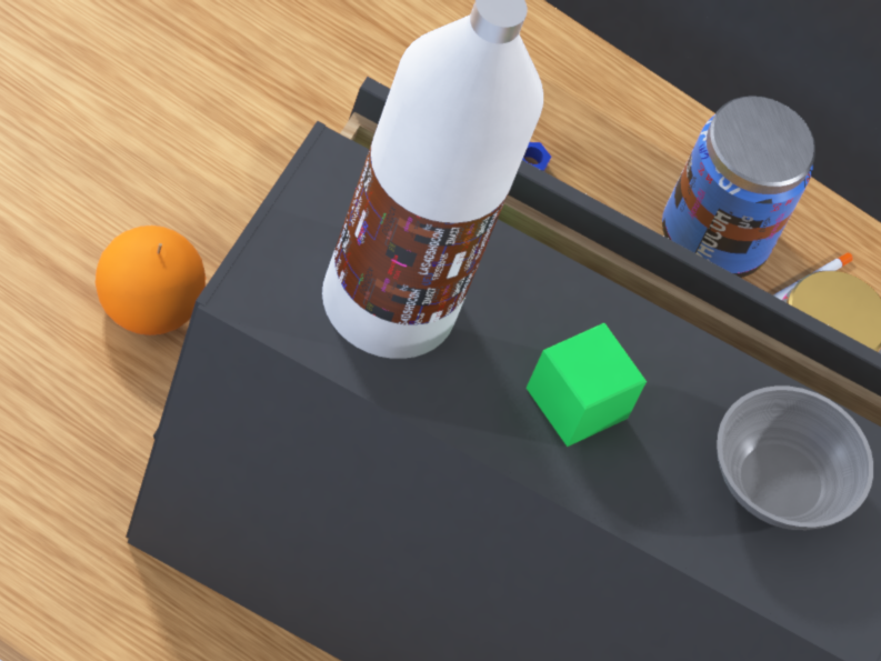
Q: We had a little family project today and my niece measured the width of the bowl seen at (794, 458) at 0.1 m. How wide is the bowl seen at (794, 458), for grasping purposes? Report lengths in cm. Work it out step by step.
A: Physical span = 10.0 cm (given)
No estimate is needed, so the answer is 10.0 cm.
